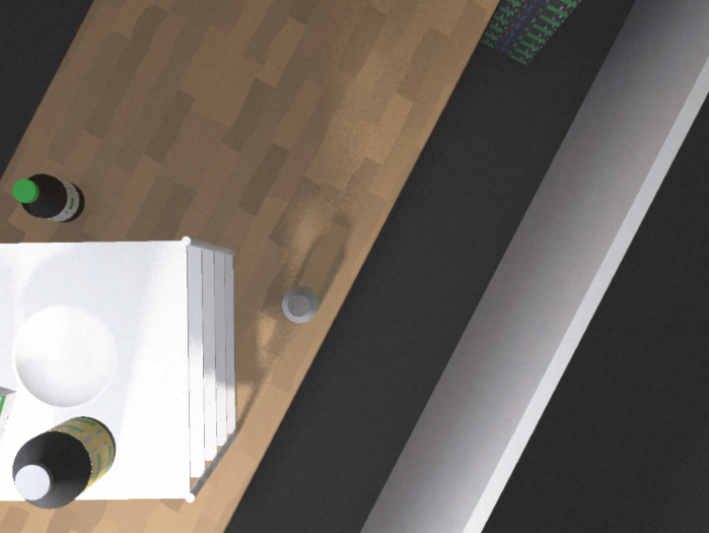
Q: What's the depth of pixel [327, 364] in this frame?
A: 8.7 feet.
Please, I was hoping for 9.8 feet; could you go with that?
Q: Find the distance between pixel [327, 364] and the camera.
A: 8.7 feet.
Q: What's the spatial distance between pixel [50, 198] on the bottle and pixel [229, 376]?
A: 1.2 feet.
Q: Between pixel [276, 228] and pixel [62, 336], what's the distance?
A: 2 feet.
